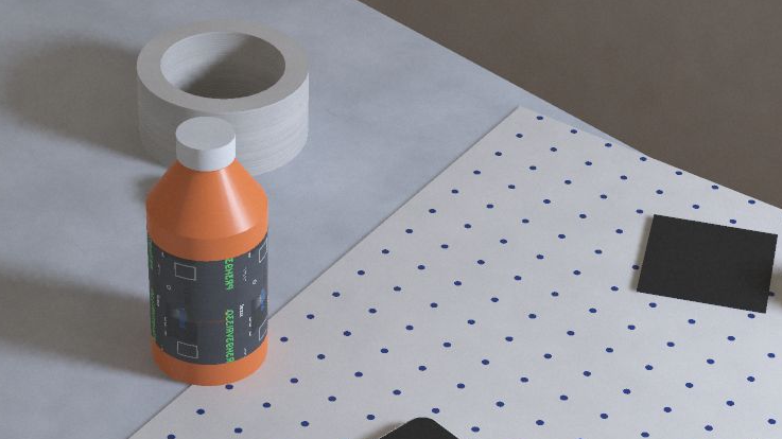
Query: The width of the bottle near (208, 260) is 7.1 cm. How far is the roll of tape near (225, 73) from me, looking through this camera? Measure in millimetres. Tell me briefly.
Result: 1562 millimetres.
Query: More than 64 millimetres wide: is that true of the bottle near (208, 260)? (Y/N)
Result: Y
